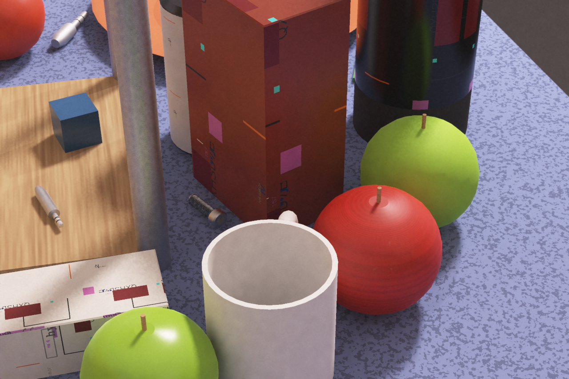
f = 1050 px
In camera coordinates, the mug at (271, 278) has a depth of 0.613 m.
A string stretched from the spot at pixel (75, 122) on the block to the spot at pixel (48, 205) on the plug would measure 0.078 m.
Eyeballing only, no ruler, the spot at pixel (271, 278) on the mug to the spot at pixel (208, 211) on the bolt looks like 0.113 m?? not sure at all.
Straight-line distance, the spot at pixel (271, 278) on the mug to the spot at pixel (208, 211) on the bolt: 0.115 m.
